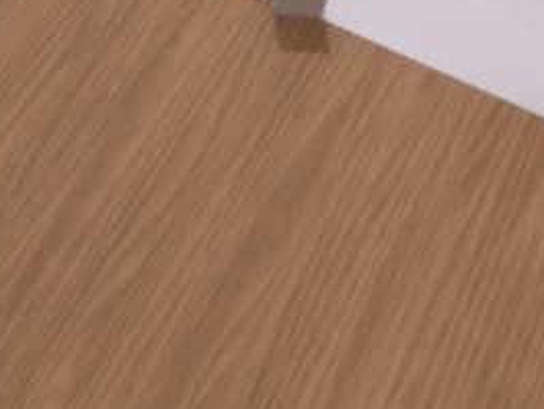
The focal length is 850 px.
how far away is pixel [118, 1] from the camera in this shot About 34.3 centimetres from the camera.
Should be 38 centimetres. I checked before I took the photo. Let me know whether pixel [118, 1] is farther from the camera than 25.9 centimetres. Yes
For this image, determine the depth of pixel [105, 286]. That's 31.7 centimetres.
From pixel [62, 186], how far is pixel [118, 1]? 9.7 centimetres
